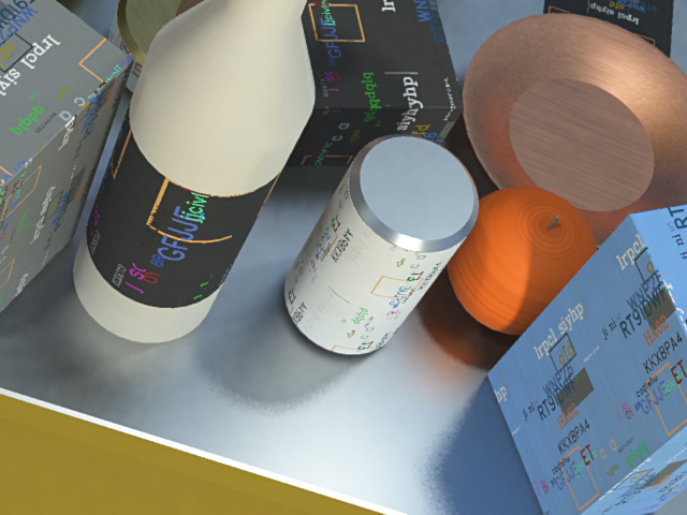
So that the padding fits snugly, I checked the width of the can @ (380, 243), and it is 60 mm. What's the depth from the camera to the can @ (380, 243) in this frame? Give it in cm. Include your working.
True span = 6.0 cm, as given
Opposite edges: (325, 209), (432, 280)
Span in the image = sqrt((432 - 325)**2 + (280 - 209)**2) = 128 px
Focal length ~ 1710 px
Distance = focal length * true span / span in the image = 1710 * 6.0 / 128 = 80.2 cm
